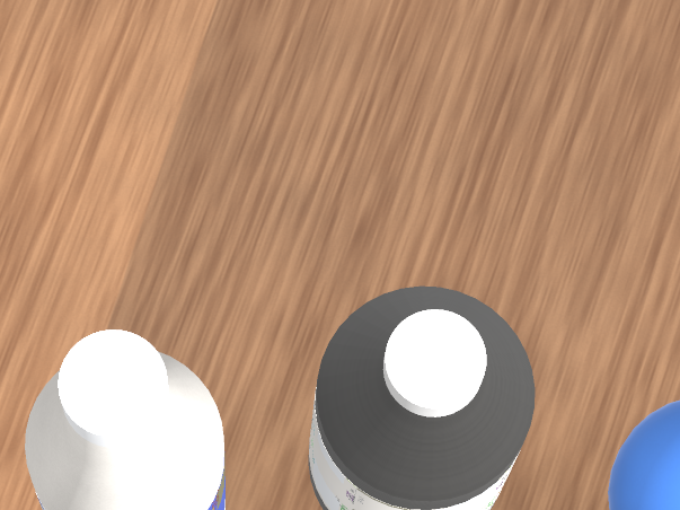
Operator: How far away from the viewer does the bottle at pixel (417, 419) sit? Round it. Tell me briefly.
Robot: Roughly 38 inches.
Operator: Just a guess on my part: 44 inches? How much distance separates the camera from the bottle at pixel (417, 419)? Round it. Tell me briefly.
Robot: Close to 38 inches.
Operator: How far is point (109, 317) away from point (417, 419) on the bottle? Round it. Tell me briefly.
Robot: Close to 8 inches.
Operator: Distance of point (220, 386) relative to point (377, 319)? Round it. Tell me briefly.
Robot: It comes to 6 inches.
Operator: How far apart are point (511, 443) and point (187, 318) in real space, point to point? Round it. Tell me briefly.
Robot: They're about 7 inches apart.
